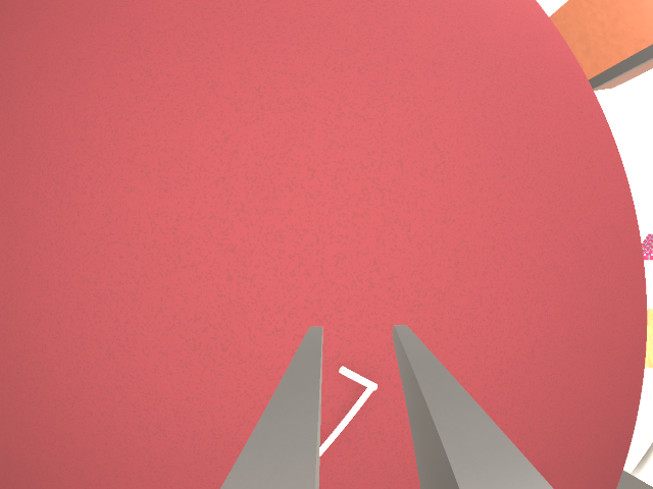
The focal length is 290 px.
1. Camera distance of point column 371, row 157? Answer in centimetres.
18.5
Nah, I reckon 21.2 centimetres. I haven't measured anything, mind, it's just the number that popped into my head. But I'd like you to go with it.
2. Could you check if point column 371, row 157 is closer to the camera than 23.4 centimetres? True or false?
True.
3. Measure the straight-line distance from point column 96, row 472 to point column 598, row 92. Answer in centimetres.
293
